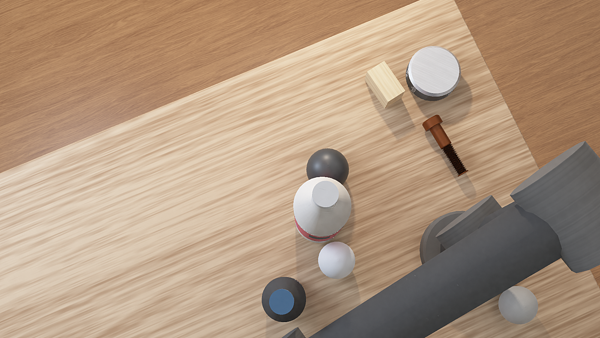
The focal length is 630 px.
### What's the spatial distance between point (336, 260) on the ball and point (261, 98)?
29.6 centimeters

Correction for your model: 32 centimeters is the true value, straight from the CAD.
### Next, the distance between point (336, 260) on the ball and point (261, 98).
32 centimeters

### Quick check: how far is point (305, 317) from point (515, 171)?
44.4 centimeters

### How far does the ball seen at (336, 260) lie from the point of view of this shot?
101.5 centimeters

